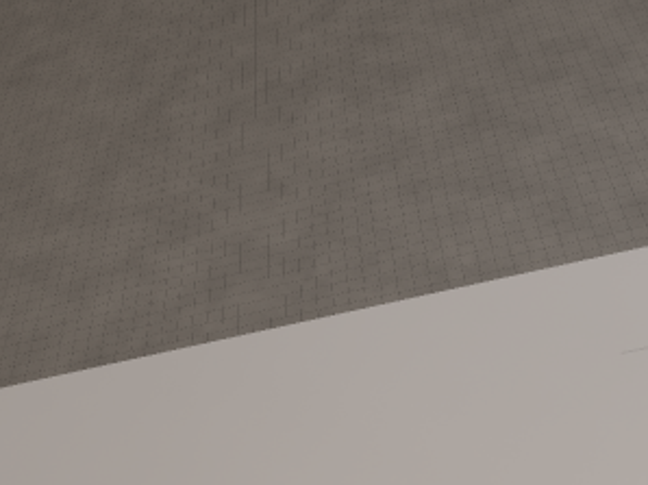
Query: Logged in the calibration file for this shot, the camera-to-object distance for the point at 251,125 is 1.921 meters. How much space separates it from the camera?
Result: According to the information above, 1.921 meters.
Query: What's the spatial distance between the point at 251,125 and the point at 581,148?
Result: Straight line: 0.605 meters.
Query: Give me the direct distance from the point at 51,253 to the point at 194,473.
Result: Straight line: 1.583 meters.
